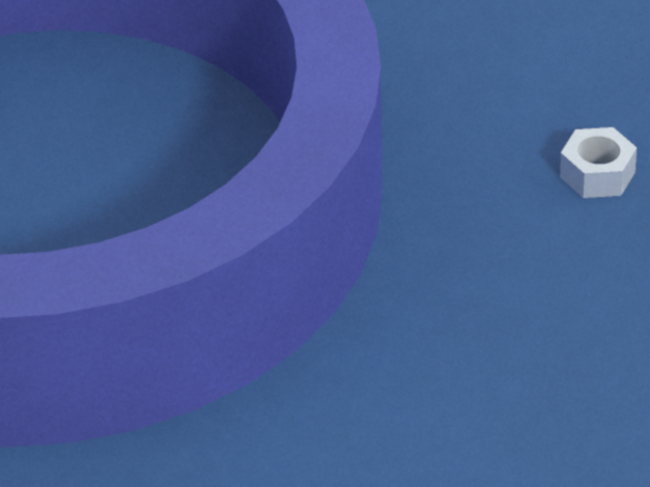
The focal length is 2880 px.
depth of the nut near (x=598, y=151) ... 0.422 meters
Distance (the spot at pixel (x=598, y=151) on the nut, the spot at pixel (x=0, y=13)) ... 0.095 meters
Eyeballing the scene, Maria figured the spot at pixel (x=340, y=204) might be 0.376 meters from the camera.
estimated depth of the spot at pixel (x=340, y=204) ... 0.39 meters
